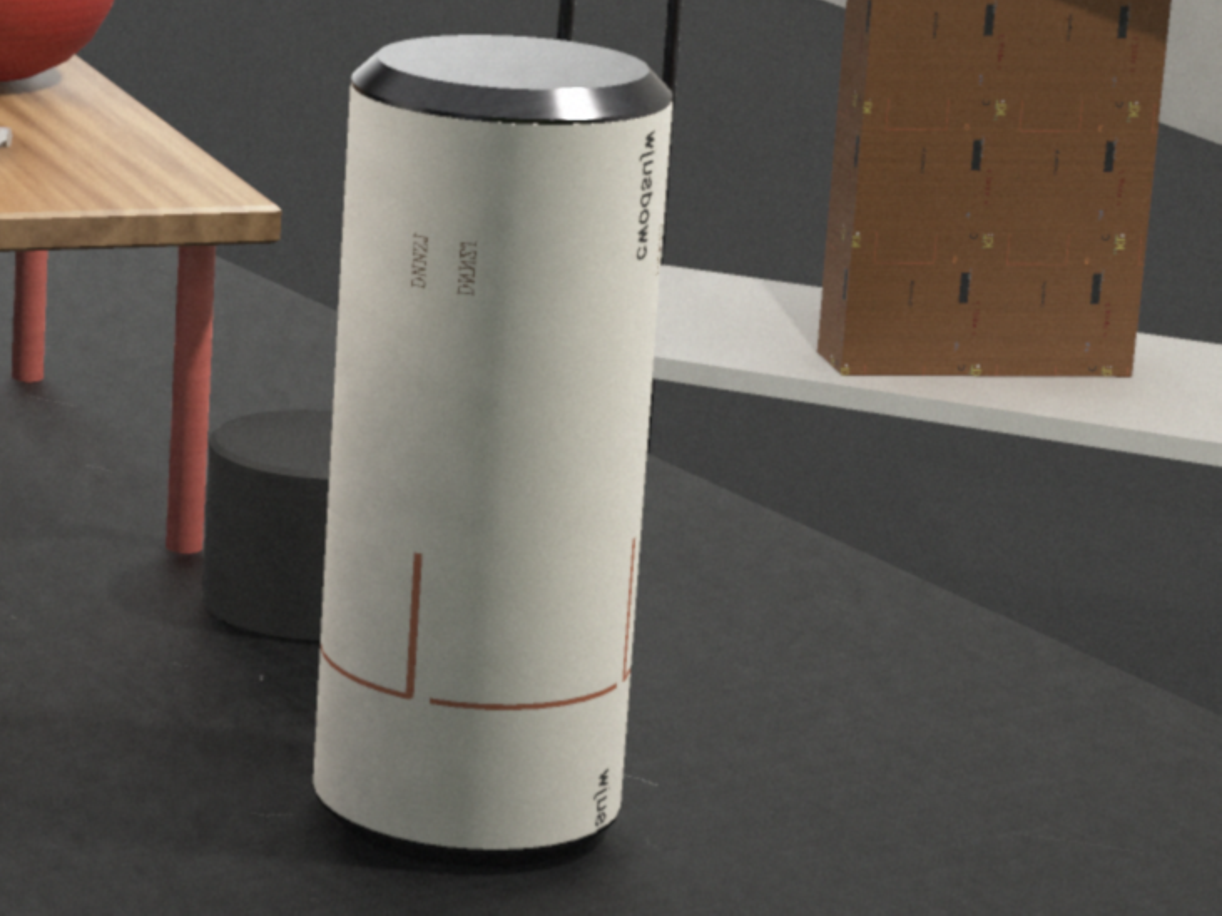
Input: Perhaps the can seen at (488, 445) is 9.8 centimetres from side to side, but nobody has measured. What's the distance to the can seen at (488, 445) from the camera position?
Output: Seen from the camera, the can seen at (488, 445) lies at a depth of 64.9 centimetres.
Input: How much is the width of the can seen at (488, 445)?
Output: The can seen at (488, 445) measures 5.2 centimetres across.
